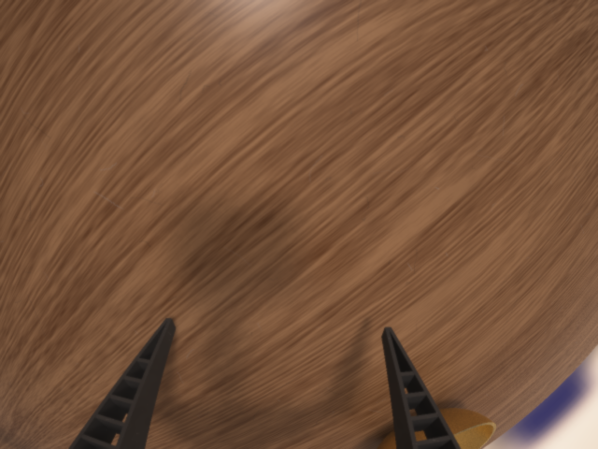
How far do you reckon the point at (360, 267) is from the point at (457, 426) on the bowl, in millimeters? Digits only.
159
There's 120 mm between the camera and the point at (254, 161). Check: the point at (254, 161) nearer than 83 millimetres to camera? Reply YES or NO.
NO
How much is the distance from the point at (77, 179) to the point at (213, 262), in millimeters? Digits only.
74
